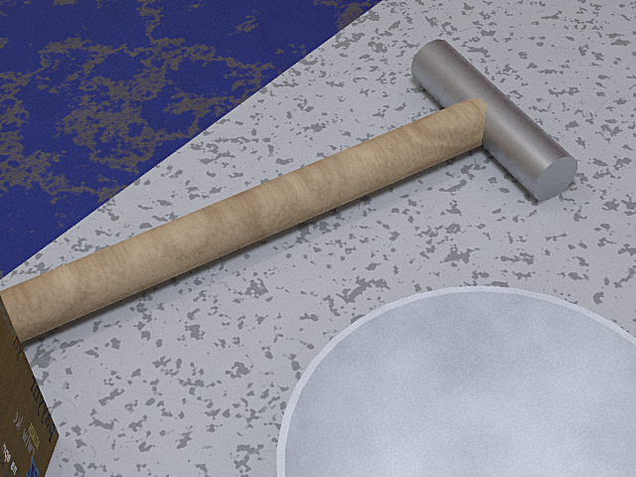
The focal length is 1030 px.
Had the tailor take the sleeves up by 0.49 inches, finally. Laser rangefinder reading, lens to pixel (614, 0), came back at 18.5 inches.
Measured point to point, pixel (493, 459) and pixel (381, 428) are 1.4 inches apart.
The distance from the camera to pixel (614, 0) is 18.5 inches.
